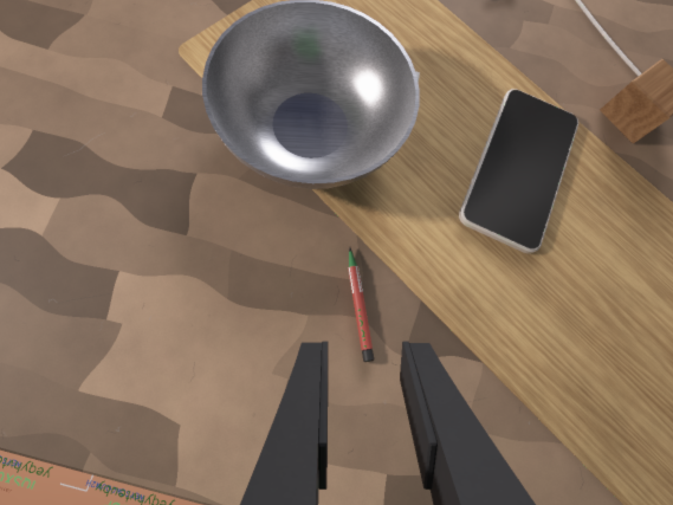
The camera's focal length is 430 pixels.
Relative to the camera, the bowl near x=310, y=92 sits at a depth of 38.9 cm.
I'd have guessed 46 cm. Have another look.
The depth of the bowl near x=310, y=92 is 38.9 cm.
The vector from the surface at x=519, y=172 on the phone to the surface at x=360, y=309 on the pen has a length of 18.9 cm.
